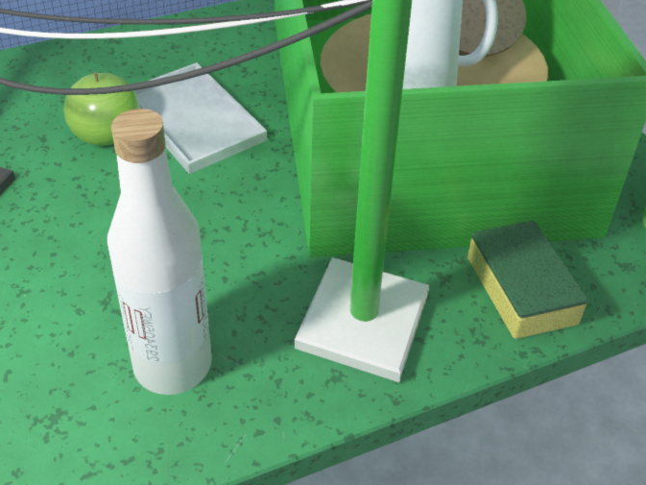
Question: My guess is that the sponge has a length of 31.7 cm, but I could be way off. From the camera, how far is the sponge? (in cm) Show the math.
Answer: Physical span ≈ 9.2 cm
Edge pixels: (498, 228), (556, 328)
Span in the image = √((556 - 498)² + (328 - 228)²) = 116 px
Focal length ≈ 830 px
Depth = focal length × physical span / span in the image = 830 × 9.2 / 116 = 65.8 cm
